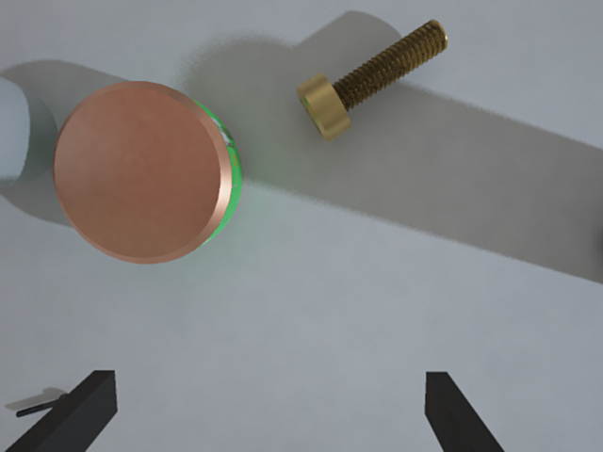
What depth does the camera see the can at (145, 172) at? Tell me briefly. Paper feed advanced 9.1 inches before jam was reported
It's 6.7 inches away.
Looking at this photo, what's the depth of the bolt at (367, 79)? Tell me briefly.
The depth is 6.9 inches.
